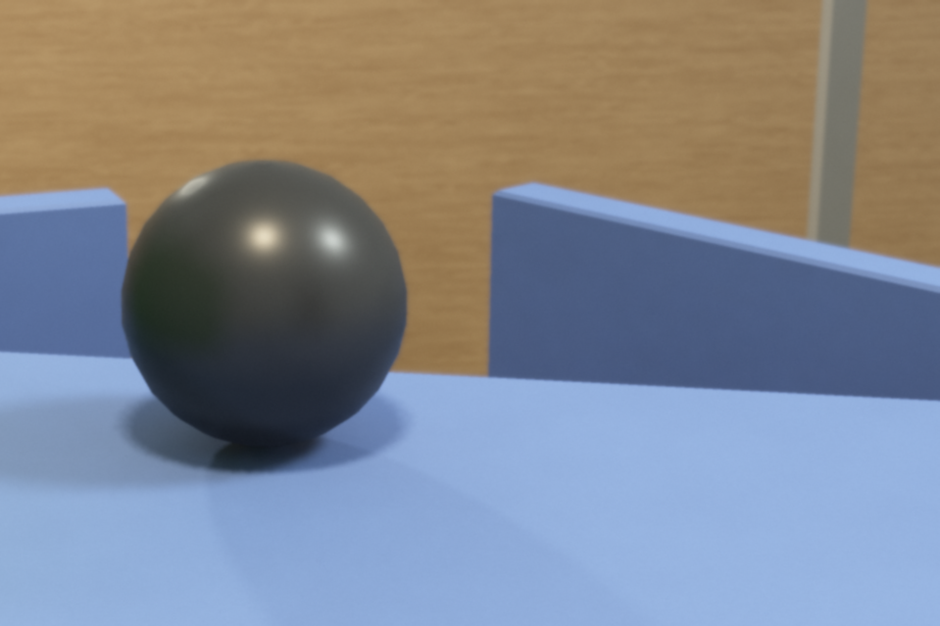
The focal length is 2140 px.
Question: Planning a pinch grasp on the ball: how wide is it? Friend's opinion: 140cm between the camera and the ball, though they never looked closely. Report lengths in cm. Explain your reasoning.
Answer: Depth ≈ 31.1 cm
Edge pixels: (122, 303), (406, 303)
Apparent size = 406 - 122 = 284 px
Actual size = depth · apparent size / focal length = 31.1 · 284 / 2140 = 4.1 cm
